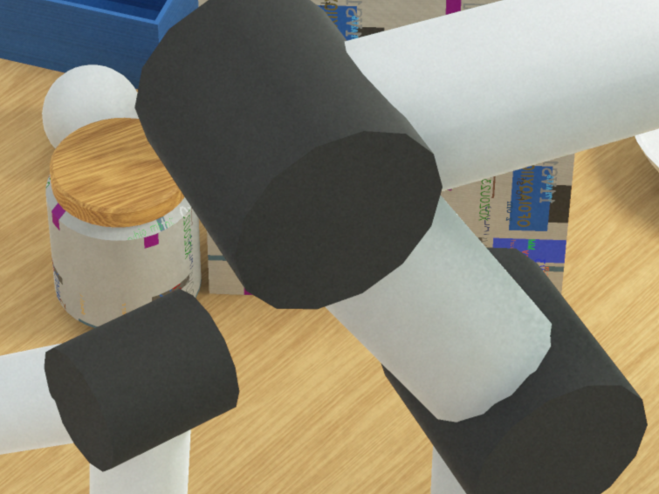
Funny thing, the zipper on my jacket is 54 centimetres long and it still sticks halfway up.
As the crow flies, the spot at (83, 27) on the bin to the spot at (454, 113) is 64 centimetres.
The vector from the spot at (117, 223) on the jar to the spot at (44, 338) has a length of 10 centimetres.
